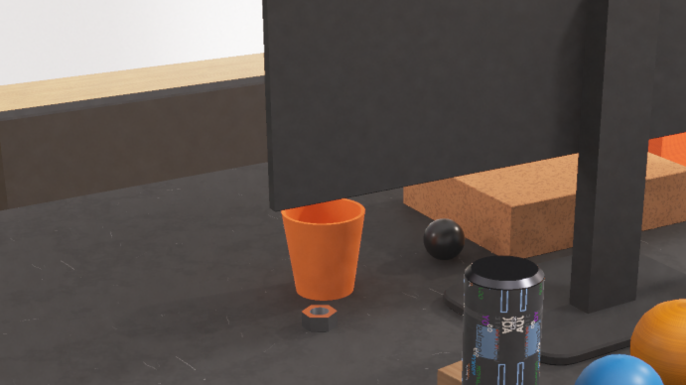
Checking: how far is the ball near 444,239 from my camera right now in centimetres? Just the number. 117.7
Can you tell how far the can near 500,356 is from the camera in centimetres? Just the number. 82.6
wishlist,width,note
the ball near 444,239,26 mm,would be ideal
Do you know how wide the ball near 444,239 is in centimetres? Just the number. 3.8
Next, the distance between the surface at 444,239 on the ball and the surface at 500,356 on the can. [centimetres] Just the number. 36.5
